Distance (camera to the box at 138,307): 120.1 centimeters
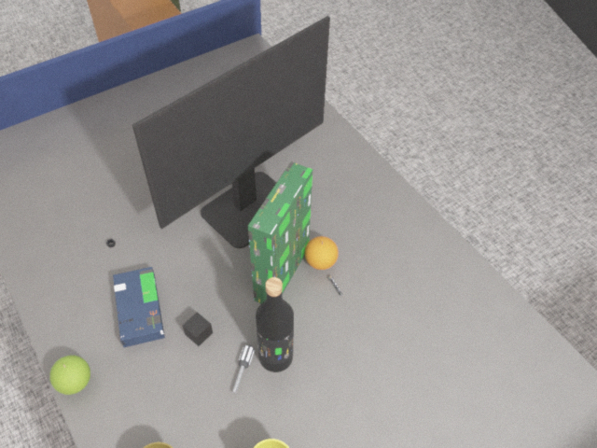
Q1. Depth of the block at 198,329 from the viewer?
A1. 116.6 centimeters from the camera.

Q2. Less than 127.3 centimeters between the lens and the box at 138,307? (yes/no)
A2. yes

